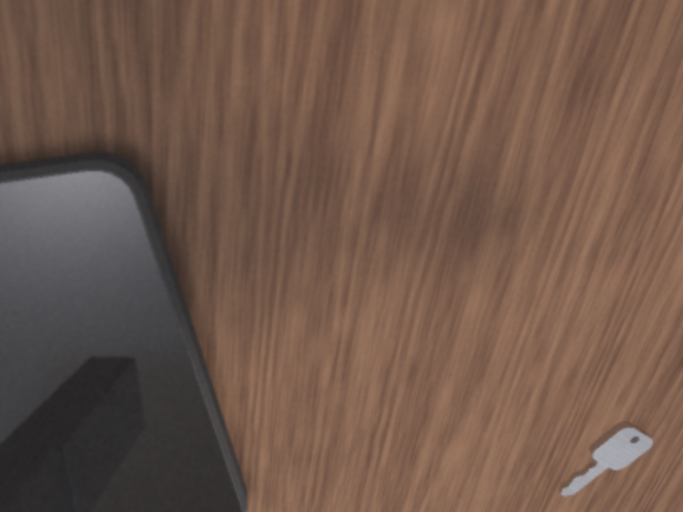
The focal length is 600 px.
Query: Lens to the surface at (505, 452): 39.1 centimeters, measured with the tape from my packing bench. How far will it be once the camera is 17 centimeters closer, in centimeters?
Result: 22.1 centimeters
